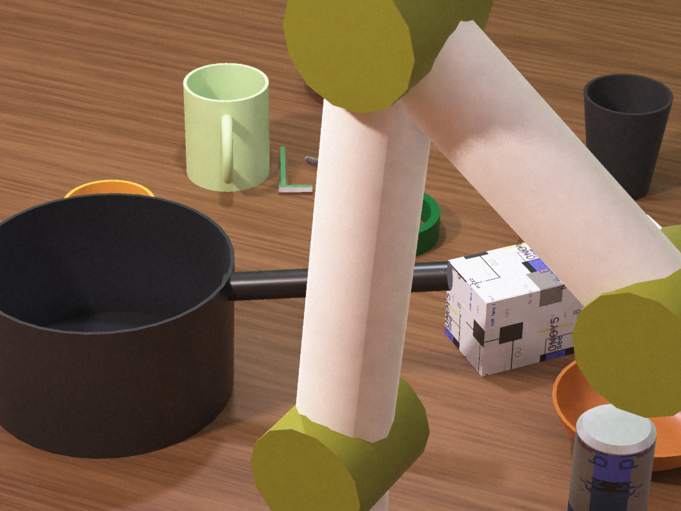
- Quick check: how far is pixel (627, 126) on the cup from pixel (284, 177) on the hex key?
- 0.32 m.
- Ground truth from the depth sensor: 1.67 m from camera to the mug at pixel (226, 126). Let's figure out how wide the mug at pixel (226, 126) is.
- 0.08 m.
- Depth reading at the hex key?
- 1.74 m.
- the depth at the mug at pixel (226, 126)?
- 1.67 m.
